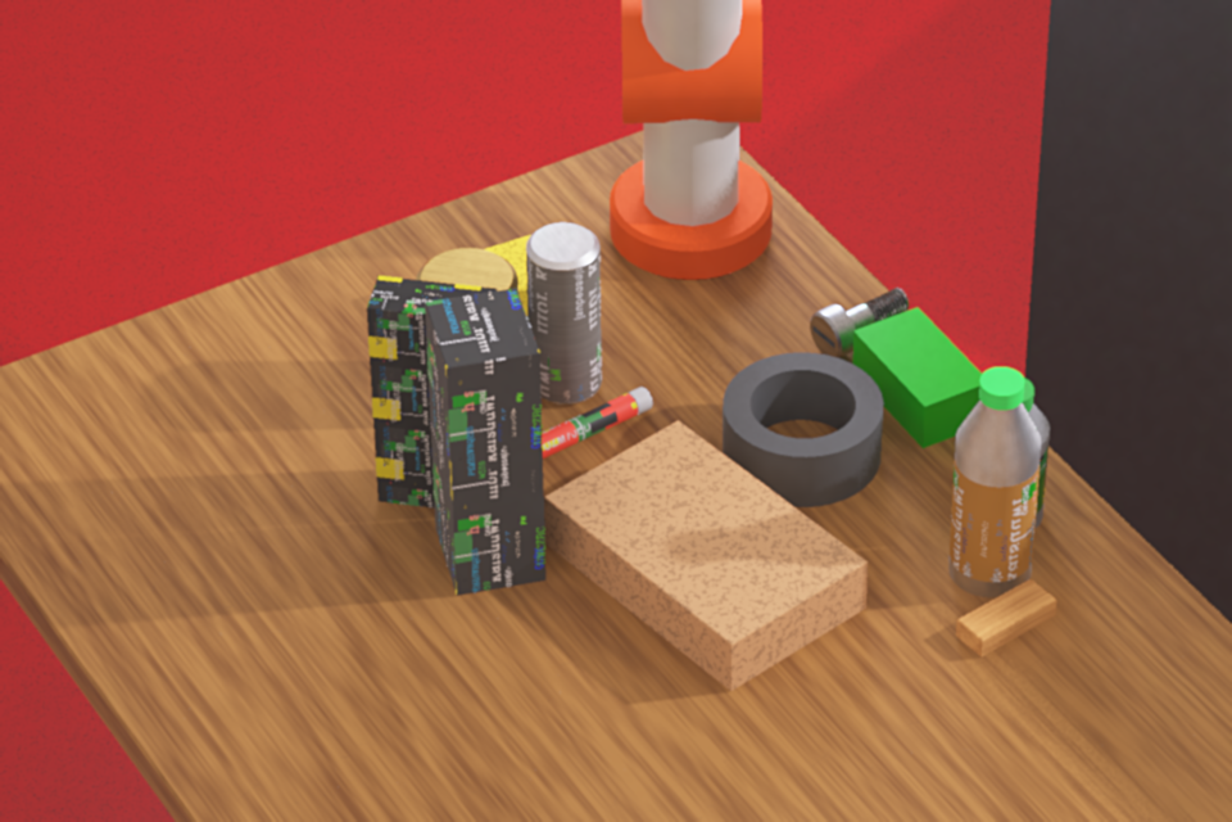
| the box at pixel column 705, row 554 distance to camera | 297 cm. |
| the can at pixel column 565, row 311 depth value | 310 cm. |
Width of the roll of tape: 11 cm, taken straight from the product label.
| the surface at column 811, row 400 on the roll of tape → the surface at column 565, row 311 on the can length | 19 cm. |
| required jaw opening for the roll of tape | 11 cm. |
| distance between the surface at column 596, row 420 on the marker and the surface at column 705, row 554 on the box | 19 cm. |
